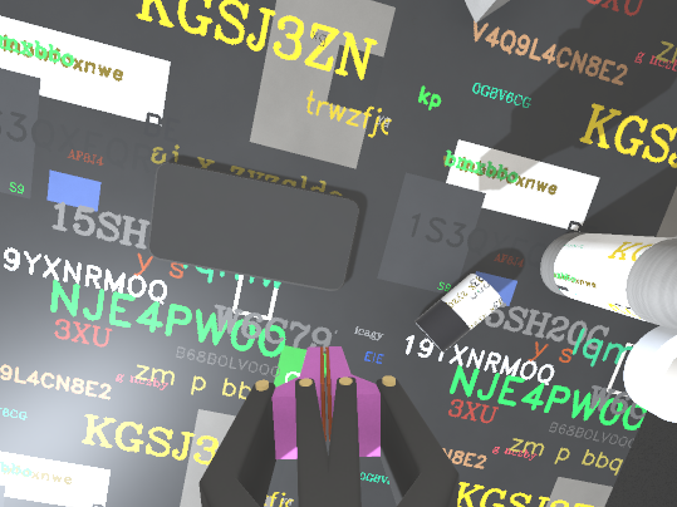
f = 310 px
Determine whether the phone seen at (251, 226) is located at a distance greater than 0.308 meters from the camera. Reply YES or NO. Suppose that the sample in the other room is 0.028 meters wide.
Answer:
NO
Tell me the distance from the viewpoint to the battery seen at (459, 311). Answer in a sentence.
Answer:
The camera is 0.244 meters from the battery seen at (459, 311).
